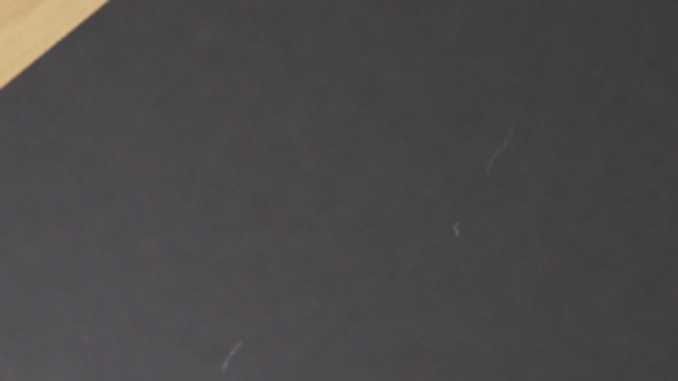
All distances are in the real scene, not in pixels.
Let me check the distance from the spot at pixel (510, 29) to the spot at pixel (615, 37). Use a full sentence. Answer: Between the spot at pixel (510, 29) and the spot at pixel (615, 37), the distance is 24 millimeters.
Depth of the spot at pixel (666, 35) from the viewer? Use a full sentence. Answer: The spot at pixel (666, 35) is at a depth of 227 millimeters.
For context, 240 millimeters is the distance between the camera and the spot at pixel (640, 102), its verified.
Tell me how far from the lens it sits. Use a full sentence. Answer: Along the camera's viewing axis, the spot at pixel (640, 102) is 240 millimeters out.
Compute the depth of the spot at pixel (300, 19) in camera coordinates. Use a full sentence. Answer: The distance between the lens and the spot at pixel (300, 19) is 218 millimeters.
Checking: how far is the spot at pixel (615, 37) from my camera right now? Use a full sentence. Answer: The depth of the spot at pixel (615, 37) is 230 millimeters.
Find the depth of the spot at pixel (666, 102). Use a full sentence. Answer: The depth of the spot at pixel (666, 102) is 241 millimeters.
